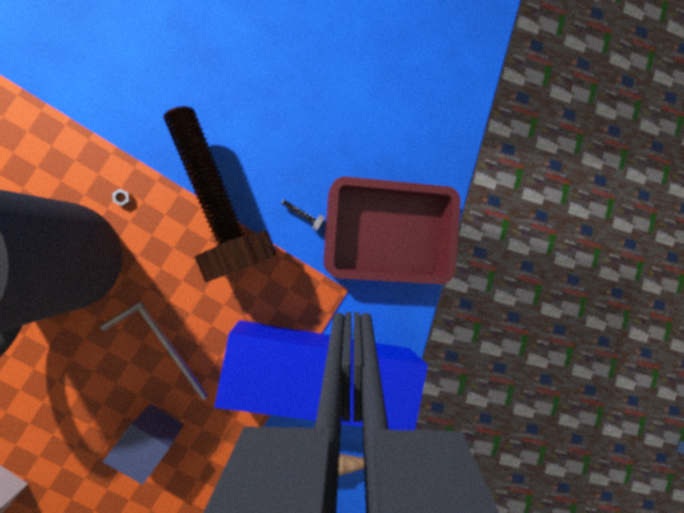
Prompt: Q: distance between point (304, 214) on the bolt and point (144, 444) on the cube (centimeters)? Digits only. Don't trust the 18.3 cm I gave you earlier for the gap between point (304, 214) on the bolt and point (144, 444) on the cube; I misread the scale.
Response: 17.7

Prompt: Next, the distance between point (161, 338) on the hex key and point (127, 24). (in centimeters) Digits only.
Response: 21.3

